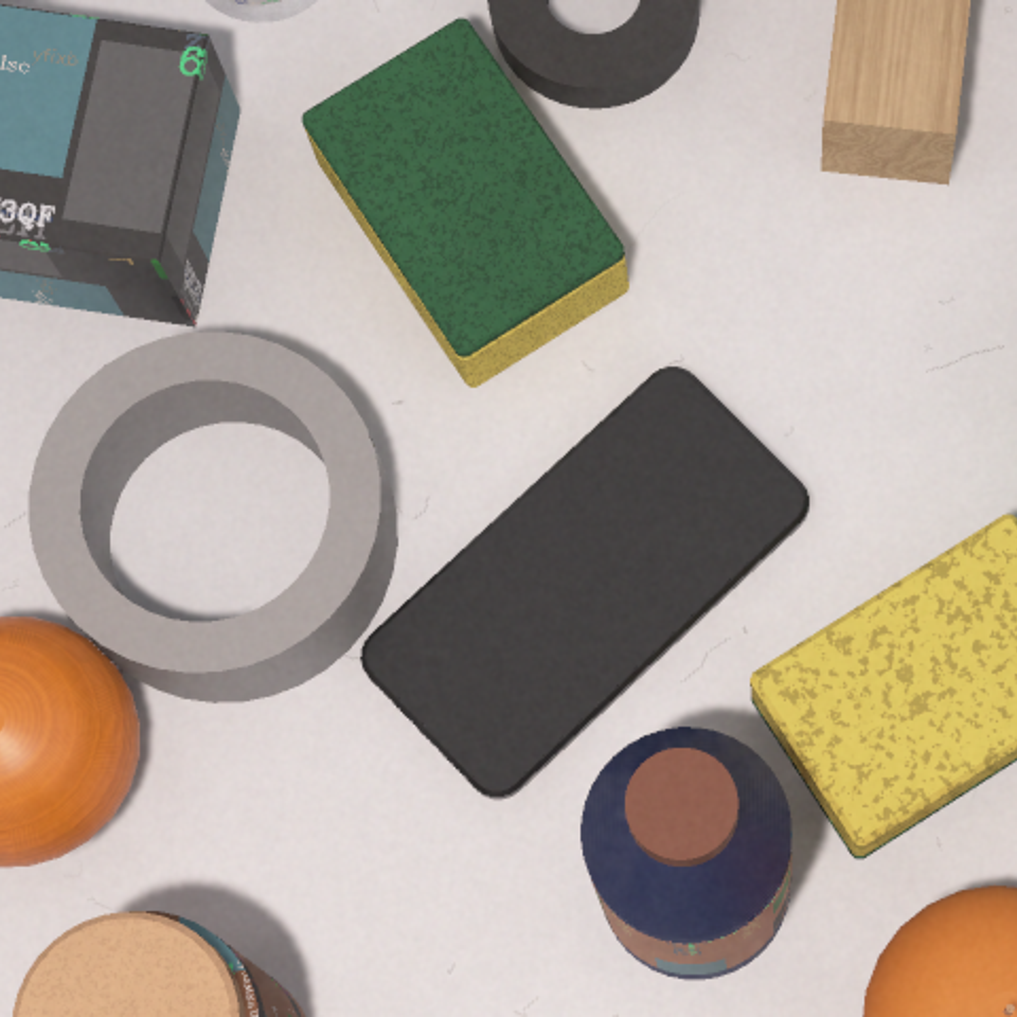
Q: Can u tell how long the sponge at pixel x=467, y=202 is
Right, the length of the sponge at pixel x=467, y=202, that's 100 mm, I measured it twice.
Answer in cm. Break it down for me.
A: Actual size = 10.0 cm (your figure)
No estimate is needed, so the answer is 10.0 cm.
